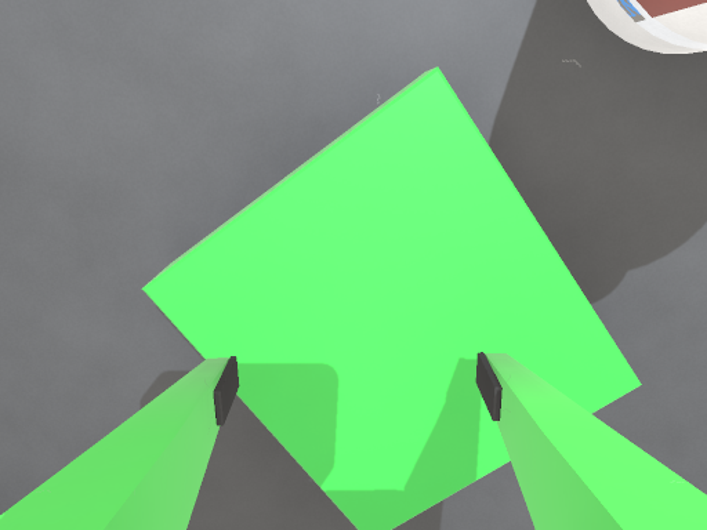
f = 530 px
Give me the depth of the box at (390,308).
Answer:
Around 15.1 centimetres.
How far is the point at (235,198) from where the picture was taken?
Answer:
Around 16.8 centimetres.
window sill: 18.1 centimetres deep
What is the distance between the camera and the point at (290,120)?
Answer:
Around 16.1 centimetres.
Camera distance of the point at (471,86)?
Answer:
Around 15.8 centimetres.
